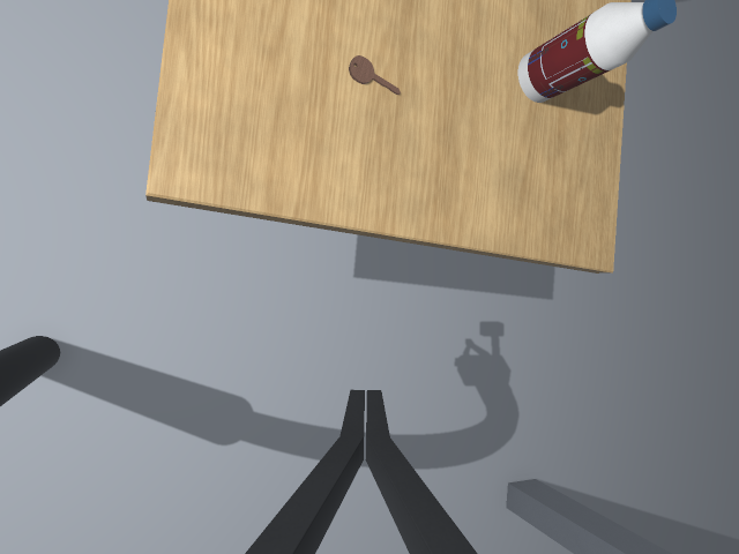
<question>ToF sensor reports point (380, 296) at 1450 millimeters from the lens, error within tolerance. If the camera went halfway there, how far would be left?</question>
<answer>725 millimeters</answer>
